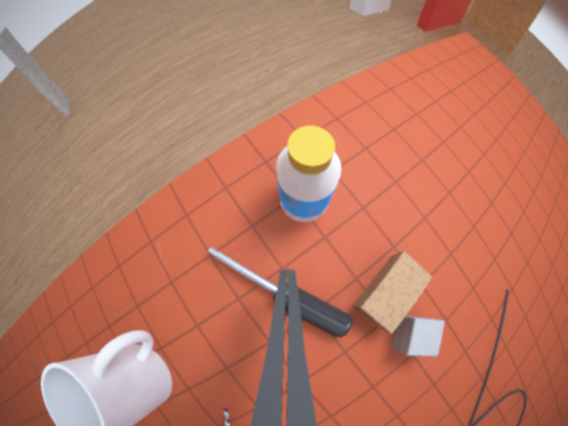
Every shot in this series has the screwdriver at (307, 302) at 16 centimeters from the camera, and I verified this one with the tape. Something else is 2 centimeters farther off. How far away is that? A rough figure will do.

That comes to 18 centimeters.

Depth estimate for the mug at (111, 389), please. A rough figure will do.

It's 9 centimeters away.

